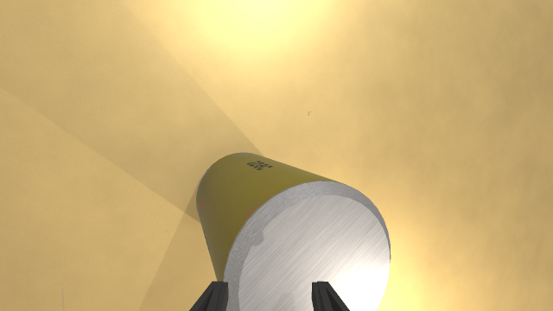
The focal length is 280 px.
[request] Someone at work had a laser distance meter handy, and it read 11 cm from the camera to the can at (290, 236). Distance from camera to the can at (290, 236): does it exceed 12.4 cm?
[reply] No
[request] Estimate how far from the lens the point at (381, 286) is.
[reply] 12.9 cm
